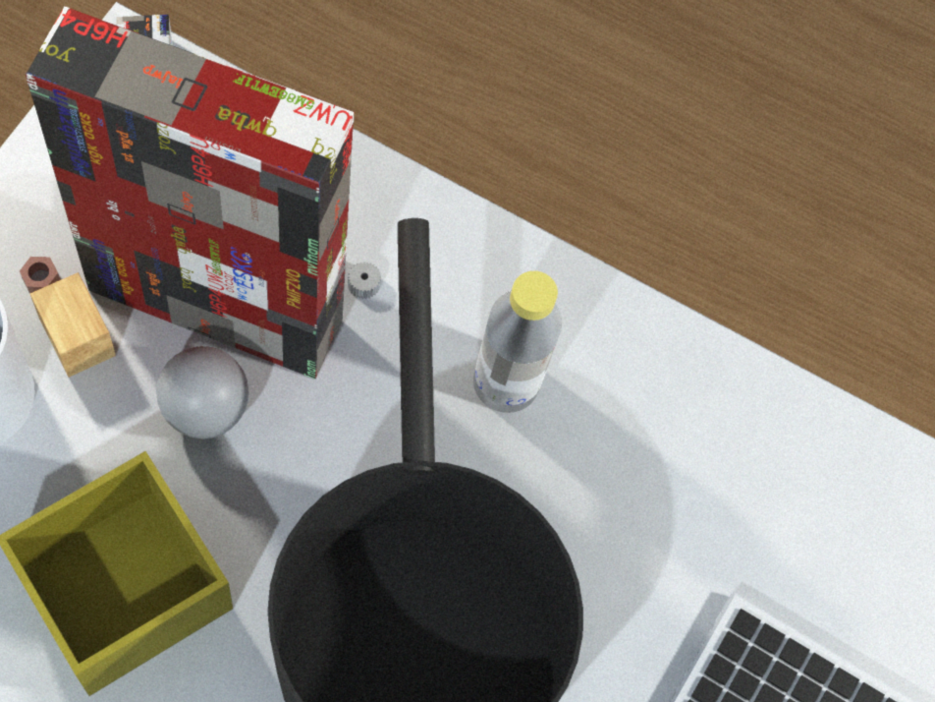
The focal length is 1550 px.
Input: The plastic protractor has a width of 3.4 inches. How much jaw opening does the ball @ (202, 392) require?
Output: About 2.5 inches.
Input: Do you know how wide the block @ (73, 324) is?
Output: About 1.6 inches.
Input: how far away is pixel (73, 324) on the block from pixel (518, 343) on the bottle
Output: About 12.8 inches.
